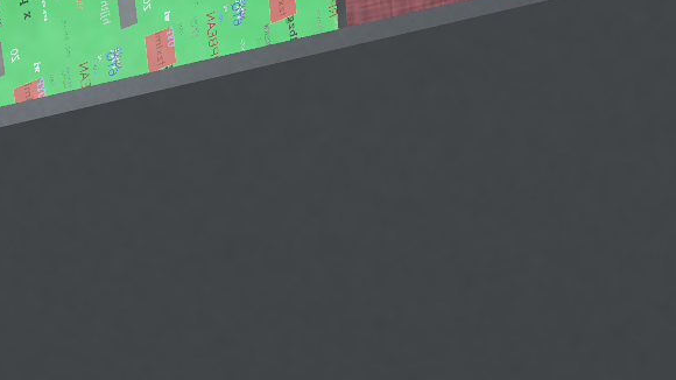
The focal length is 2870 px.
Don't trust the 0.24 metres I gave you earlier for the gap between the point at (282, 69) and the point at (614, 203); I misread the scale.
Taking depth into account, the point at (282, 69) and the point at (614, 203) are 0.19 metres apart.
